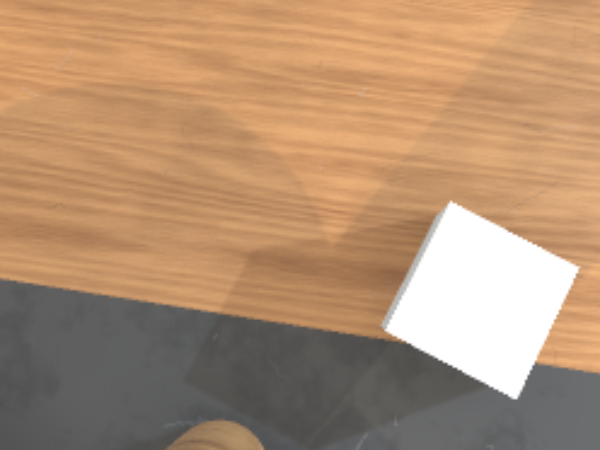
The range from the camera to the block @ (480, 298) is 296 mm.
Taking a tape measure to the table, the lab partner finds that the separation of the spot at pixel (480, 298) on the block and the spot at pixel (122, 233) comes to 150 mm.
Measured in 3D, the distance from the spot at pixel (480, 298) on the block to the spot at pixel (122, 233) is 150 mm.
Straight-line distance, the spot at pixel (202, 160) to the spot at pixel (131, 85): 44 mm.
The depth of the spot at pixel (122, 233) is 362 mm.
